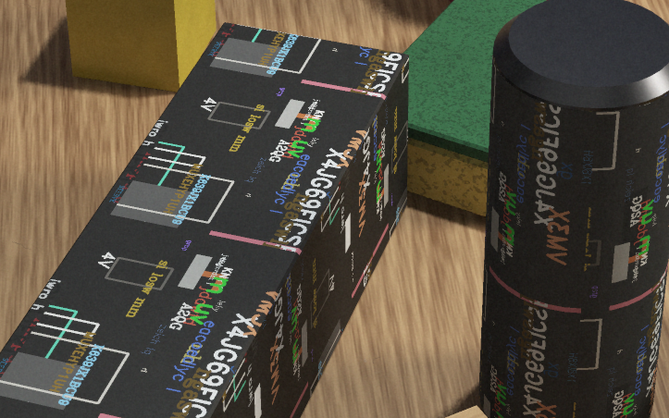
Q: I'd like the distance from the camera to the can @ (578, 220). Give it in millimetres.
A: The distance from the camera to the can @ (578, 220) is 605 mm.
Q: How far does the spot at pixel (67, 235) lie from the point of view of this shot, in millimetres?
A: The scene depth at the spot at pixel (67, 235) is 751 mm.
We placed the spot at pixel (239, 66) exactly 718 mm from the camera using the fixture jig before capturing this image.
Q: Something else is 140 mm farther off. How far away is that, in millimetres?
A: That would be 858 mm.
